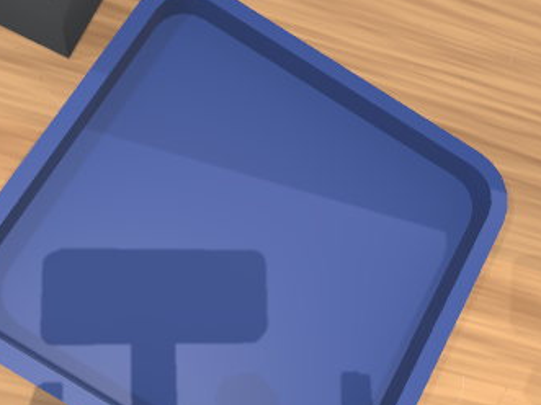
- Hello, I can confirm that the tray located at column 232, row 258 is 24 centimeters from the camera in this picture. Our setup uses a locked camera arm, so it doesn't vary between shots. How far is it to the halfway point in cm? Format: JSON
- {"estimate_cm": 12}
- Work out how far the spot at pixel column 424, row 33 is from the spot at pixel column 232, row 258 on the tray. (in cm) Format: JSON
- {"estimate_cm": 15.1}
